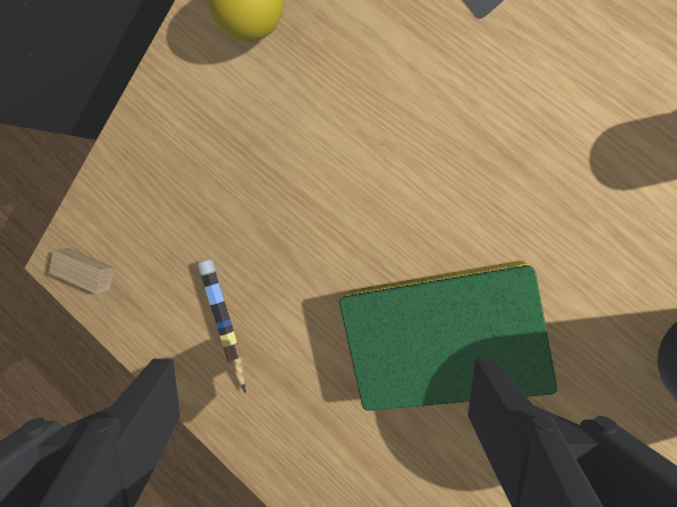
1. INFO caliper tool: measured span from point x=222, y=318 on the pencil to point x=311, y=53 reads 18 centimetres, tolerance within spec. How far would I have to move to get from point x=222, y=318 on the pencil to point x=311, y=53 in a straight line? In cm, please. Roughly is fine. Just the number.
18
